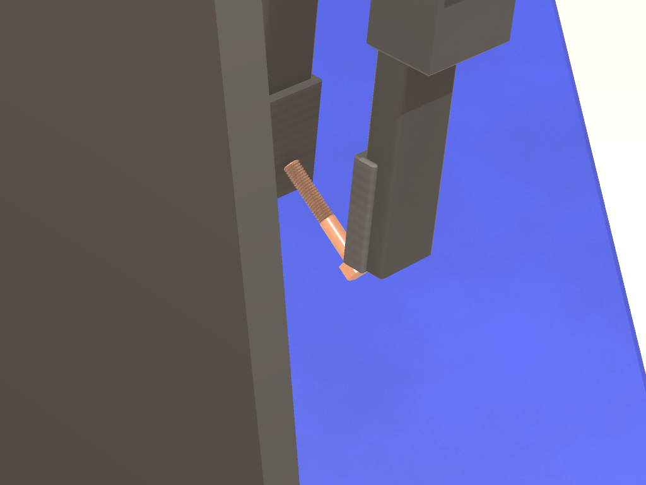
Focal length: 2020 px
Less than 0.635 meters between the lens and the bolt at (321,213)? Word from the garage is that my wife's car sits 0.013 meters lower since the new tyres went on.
Yep
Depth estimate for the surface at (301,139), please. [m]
0.556
